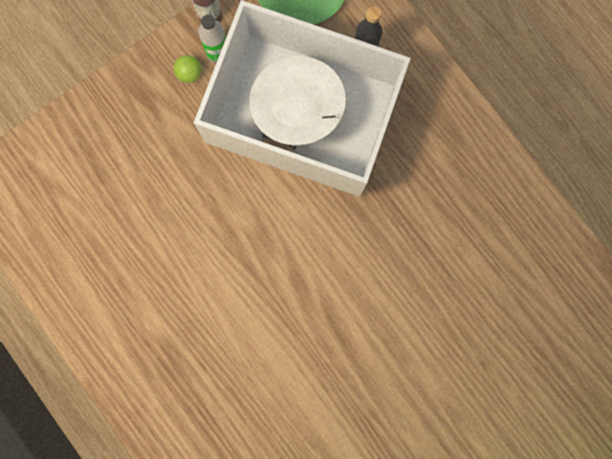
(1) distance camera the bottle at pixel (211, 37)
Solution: Approx. 1.51 m
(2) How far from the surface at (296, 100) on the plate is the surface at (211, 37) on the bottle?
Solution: Approx. 0.24 m
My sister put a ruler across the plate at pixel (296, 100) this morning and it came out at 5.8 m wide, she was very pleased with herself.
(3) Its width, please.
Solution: It looks closer to 0.22 m, so I'd double-check that 5.8 m.
